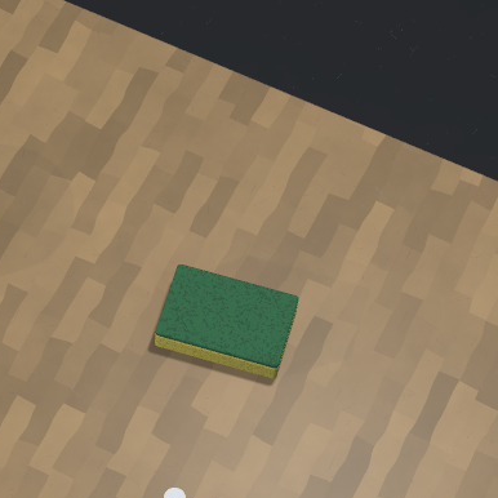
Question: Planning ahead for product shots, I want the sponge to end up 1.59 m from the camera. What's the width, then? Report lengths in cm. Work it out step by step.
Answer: Distance from the camera ≈ 174.1 cm
Opposite edges: (214, 362), (237, 280)
Apparent span = √((237 - 214)² + (362 - 280)²) = 85 px
Focal length ≈ 1980 px
Actual span = distance from the camera × apparent span / focal length = 174.1 × 85 / 1980 = 7.5 cm
